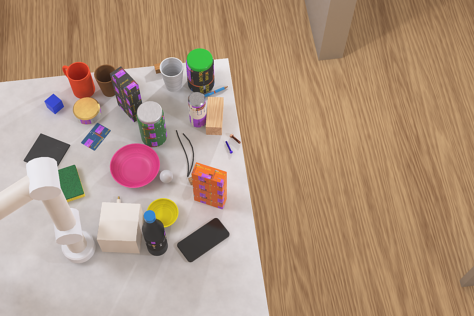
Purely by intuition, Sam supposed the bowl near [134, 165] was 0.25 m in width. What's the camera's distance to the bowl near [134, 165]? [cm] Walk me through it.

Actual size ≈ 15.0 cm
Opposite edges: (110, 165), (159, 165)
Size in pixels = 159 − 110 = 49 px
Focal length ≈ 690 px
Depth = focal length × actual size / size in pixels = 690 × 15.0 / 49 = 211.2 cm
